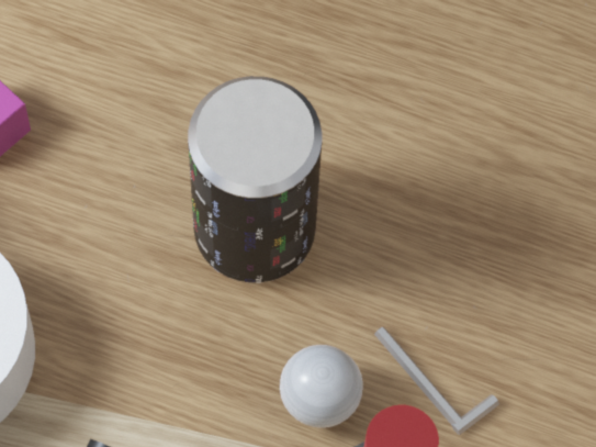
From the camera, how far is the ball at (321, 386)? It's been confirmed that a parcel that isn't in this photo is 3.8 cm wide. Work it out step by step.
Real size ≈ 4.2 cm
Endpoints: (292, 415), (350, 357)
Size in the image = √((350 - 292)² + (415 - 357)²) = 82 px
Focal length ≈ 2160 px
Distance from the camera = focal length · real size / size in the image = 2160 · 4.2 / 82 = 110.6 cm
